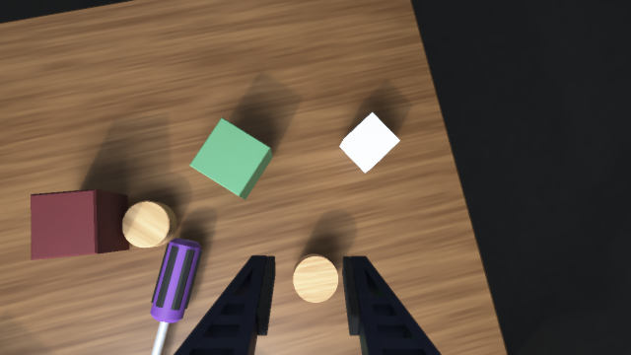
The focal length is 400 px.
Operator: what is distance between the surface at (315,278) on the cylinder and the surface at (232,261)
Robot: roughly 0.07 m
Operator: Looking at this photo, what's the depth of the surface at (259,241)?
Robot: roughly 0.314 m
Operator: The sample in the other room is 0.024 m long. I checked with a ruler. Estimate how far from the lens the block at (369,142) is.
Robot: roughly 0.298 m
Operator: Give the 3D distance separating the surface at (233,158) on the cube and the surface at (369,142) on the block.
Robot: roughly 0.1 m
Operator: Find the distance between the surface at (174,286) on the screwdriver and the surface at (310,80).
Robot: roughly 0.191 m
